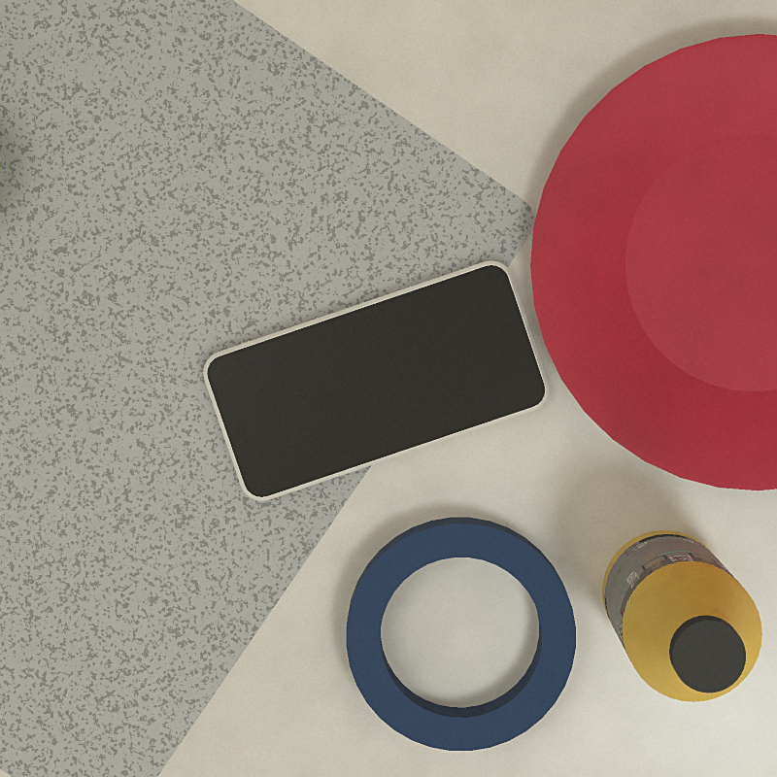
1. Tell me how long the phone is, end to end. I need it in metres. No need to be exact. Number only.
0.15
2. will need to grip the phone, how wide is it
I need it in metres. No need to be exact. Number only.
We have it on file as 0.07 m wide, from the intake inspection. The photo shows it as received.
0.07
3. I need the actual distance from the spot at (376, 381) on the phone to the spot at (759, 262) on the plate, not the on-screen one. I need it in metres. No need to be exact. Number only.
0.18
